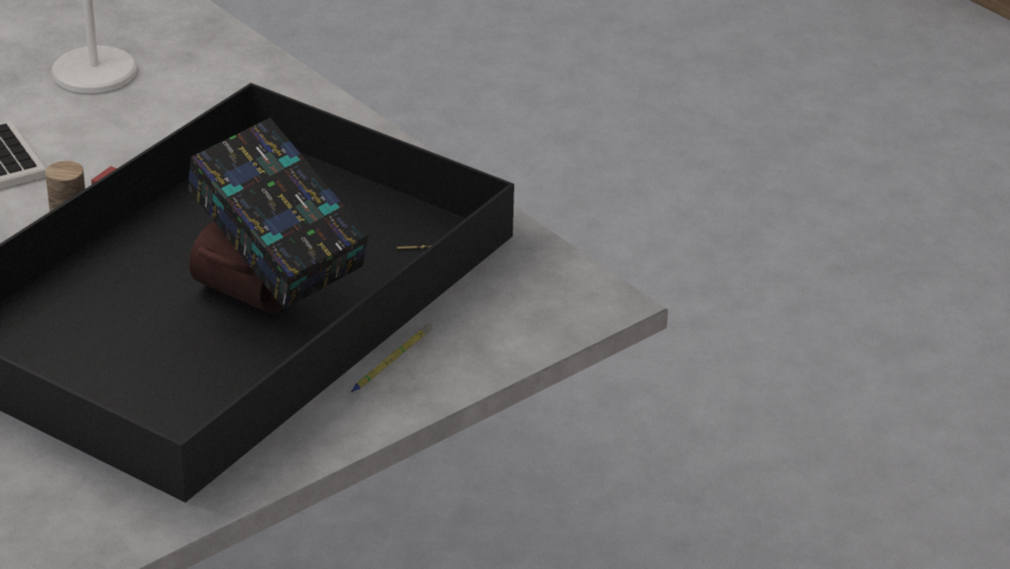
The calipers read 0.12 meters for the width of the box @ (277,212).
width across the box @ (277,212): 0.12 meters
